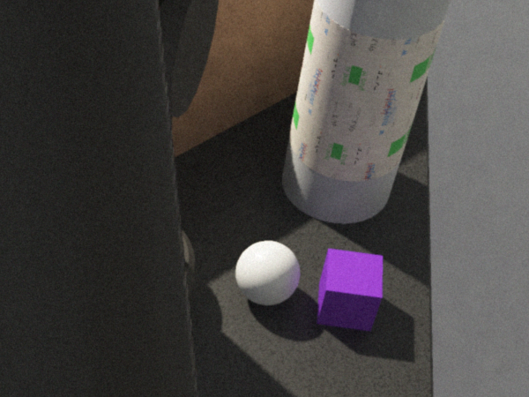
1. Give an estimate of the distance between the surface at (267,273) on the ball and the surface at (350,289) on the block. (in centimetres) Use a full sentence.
From the surface at (267,273) on the ball to the surface at (350,289) on the block it is 5cm.
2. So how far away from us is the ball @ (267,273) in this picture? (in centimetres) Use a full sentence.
The distance between the lens and the ball @ (267,273) is 57.9cm.
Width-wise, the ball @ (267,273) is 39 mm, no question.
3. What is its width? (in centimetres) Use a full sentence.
The true width of the ball @ (267,273) is 3.9cm.
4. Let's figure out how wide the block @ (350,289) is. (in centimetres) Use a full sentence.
The width of the block @ (350,289) is 3.8cm.
